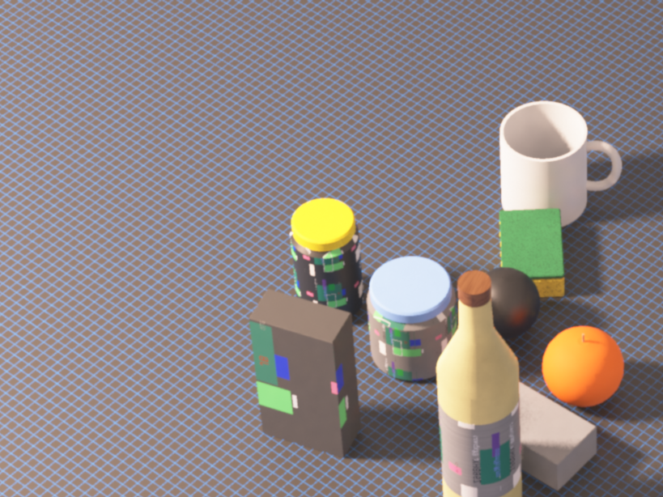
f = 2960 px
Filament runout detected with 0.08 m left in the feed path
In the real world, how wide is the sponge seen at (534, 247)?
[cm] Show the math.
Depth ~ 304.7 cm
Opposite edges: (501, 254), (562, 251)
Size in the image = sqrt((562 - 501)**2 + (254 - 251)**2) = 61 px
Real size = depth * size in the image / focal length = 304.7 * 61 / 2960 = 6.3 cm
